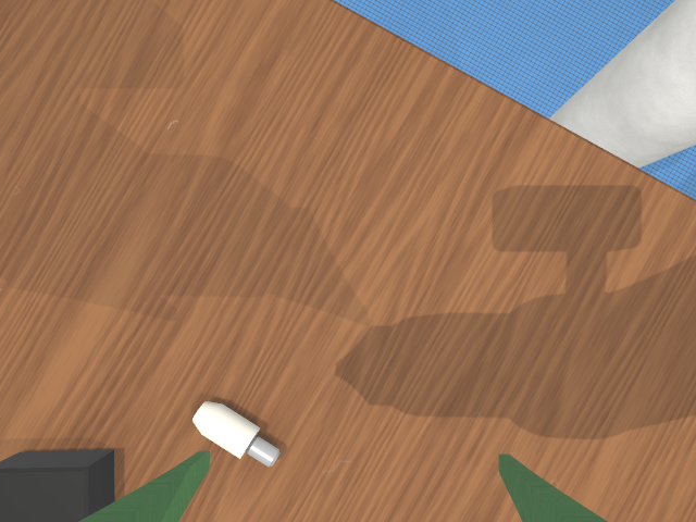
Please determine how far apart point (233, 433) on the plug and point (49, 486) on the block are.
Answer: About 7.9 centimetres
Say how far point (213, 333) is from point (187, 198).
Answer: About 6.6 centimetres
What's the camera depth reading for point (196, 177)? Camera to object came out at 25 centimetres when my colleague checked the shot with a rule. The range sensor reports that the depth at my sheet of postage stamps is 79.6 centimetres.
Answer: 25 centimetres
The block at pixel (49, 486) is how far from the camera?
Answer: About 22.5 centimetres
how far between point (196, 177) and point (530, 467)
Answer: About 21.2 centimetres
